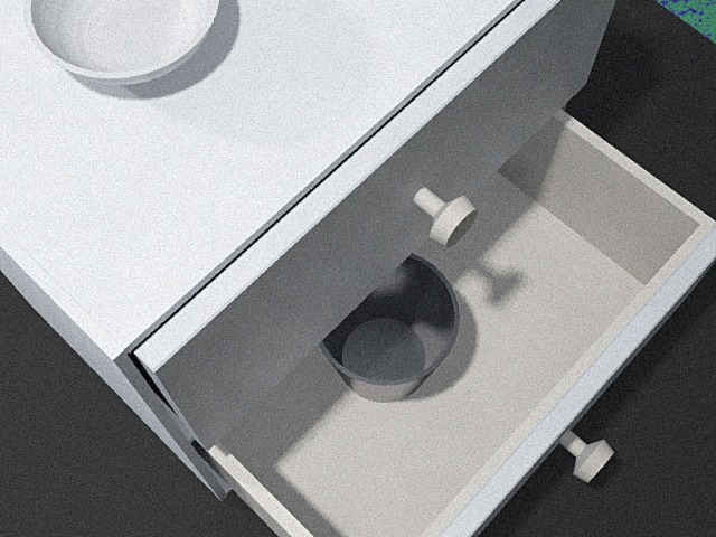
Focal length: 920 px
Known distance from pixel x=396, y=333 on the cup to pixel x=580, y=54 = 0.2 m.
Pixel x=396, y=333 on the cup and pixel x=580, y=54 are 0.2 m apart.
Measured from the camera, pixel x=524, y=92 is 0.416 m away.
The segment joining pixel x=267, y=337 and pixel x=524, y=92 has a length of 0.161 m.
